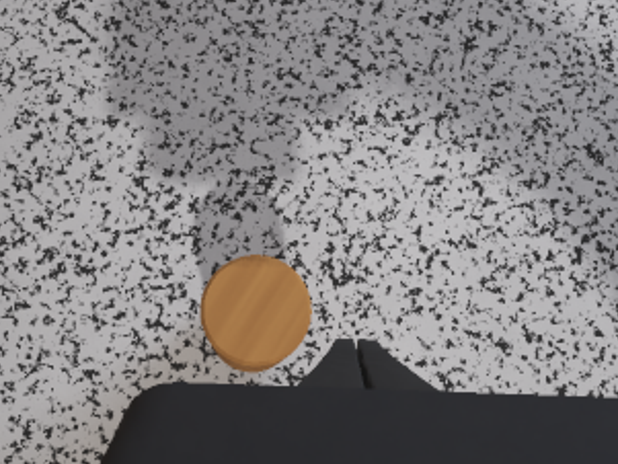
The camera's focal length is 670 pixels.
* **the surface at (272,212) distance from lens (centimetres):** 30.8
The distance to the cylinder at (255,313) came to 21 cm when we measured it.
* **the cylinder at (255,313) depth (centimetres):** 21
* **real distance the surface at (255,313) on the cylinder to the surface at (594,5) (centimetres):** 23.4
